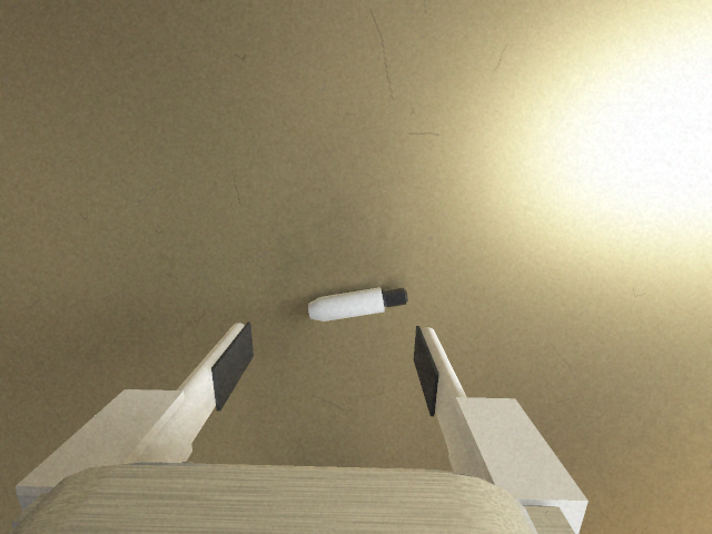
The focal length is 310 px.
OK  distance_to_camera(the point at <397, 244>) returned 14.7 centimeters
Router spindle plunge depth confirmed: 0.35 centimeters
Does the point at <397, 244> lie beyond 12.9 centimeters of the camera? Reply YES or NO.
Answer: YES
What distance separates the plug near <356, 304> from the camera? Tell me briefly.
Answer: Relative to the camera, the plug near <356, 304> sits at a depth of 14.3 centimeters.
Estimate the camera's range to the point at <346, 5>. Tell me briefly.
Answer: Measured from the camera, the point at <346, 5> is 11.9 centimeters away.
